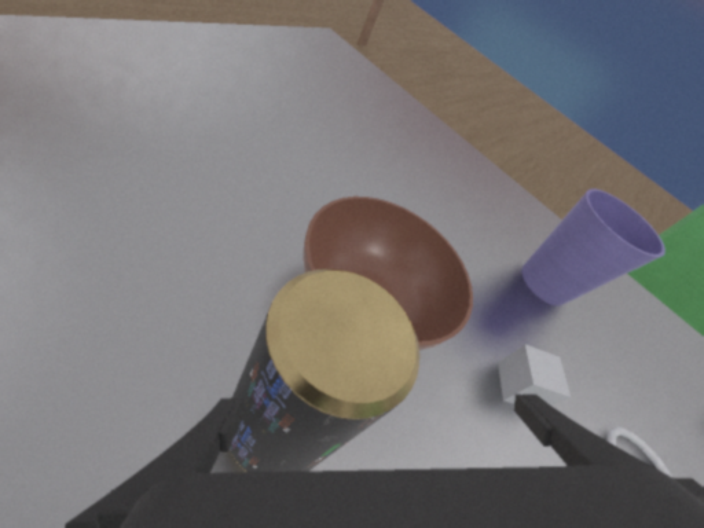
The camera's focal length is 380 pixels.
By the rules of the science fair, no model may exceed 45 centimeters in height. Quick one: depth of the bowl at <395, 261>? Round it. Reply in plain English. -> The camera is 35 centimeters from the bowl at <395, 261>.
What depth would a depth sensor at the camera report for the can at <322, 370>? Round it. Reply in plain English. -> It's about 13 centimeters away.
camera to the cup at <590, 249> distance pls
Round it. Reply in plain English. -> The cup at <590, 249> sits about 36 centimeters away.
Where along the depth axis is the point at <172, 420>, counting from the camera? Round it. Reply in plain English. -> That's 22 centimeters.
